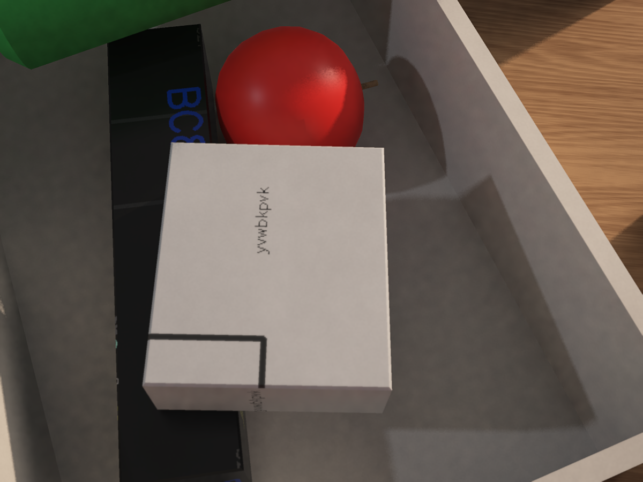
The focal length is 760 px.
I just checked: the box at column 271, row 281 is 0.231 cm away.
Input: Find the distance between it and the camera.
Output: About 0.231 m, going by the photo. Is 0.231 cm a typo?
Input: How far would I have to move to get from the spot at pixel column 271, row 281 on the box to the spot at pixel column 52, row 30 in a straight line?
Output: approximately 0.124 m
